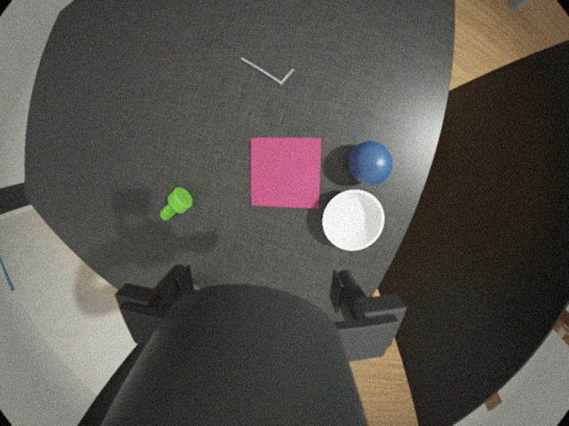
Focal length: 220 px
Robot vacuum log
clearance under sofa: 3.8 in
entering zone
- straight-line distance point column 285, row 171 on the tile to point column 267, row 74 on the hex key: 6 in
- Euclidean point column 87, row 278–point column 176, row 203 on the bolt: 24 in
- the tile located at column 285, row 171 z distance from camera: 12 in
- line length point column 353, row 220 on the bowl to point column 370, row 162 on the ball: 4 in
